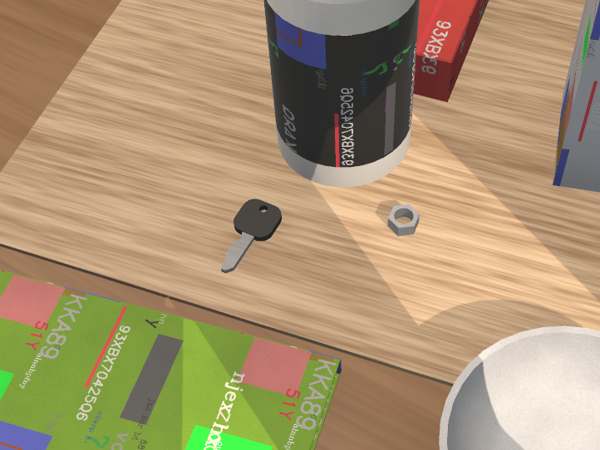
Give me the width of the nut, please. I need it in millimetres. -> 14mm
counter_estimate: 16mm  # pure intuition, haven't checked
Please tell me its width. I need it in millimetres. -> 14mm
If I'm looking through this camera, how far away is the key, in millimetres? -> 467mm
